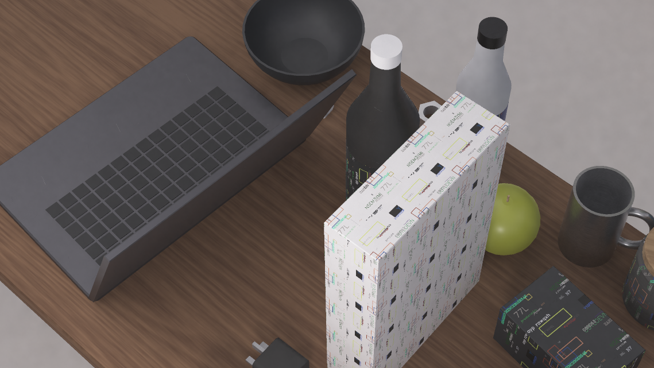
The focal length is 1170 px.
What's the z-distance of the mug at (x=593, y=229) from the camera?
Around 125.5 cm
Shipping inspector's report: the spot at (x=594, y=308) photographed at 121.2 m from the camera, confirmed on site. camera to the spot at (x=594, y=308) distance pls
That 121.2 m doesn't fit this picture. I'd estimate 121.2 cm.
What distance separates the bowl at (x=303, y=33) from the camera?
Around 151.1 cm
